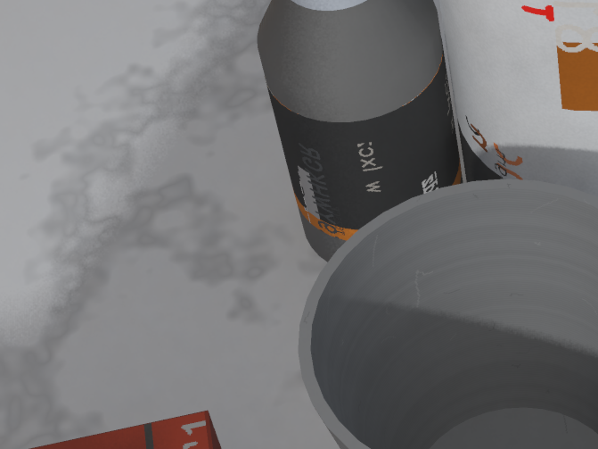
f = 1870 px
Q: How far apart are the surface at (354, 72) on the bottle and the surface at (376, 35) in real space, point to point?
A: 1.1 centimeters
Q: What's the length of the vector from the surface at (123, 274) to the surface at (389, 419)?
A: 12 centimeters
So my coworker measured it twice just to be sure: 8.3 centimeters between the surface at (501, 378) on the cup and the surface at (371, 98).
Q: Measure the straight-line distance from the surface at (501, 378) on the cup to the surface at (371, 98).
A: 8.3 centimeters
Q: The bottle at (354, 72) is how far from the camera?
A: 49.3 centimeters
